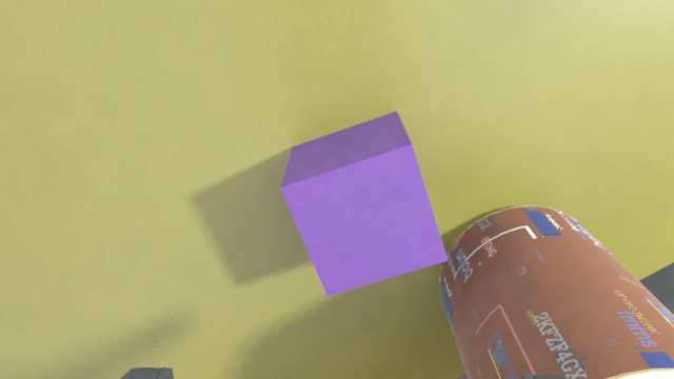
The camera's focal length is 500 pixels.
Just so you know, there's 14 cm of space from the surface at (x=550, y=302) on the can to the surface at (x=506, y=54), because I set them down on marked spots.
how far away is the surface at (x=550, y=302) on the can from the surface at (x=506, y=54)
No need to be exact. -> 14 cm.
